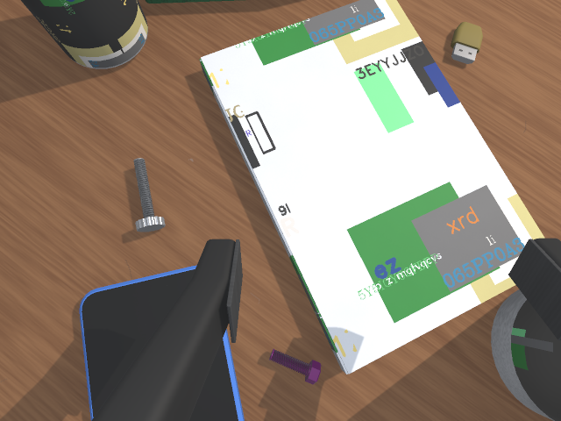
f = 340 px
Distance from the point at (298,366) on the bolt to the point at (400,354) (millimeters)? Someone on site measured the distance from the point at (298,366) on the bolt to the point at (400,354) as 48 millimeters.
The answer is 48 millimetres.
